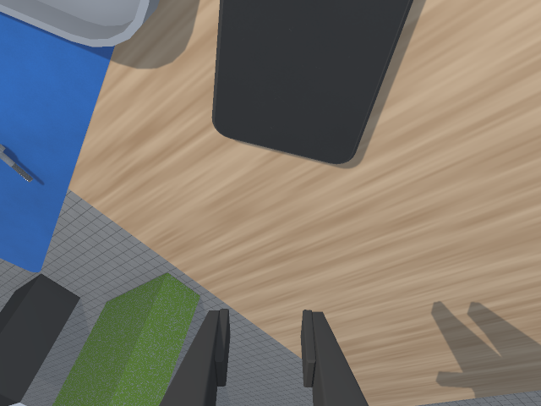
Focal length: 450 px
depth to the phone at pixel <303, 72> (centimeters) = 20.3
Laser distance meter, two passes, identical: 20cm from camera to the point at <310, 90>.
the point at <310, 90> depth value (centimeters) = 20
